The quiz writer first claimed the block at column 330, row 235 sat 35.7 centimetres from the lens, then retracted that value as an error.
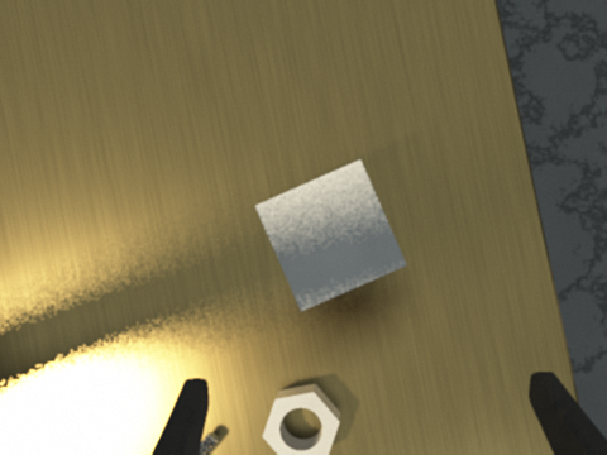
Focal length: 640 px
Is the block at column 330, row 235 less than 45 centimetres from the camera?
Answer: Yes.
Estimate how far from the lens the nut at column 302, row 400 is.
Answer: 36 centimetres.
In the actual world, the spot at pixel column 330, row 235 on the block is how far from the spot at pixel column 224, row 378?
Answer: 12.2 centimetres.
